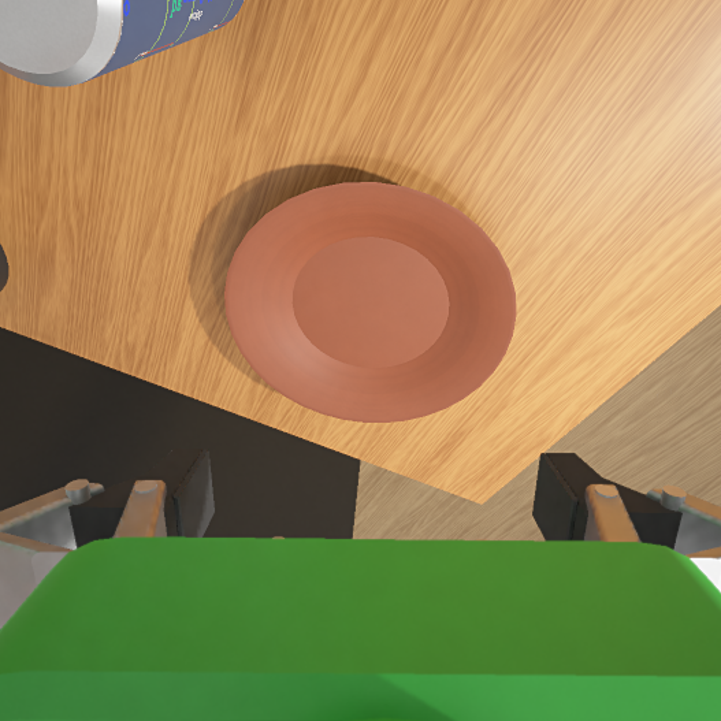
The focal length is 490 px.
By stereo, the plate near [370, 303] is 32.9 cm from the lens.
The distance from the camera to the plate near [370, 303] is 32.9 cm.
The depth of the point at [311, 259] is 31.1 cm.
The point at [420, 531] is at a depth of 215.5 cm.
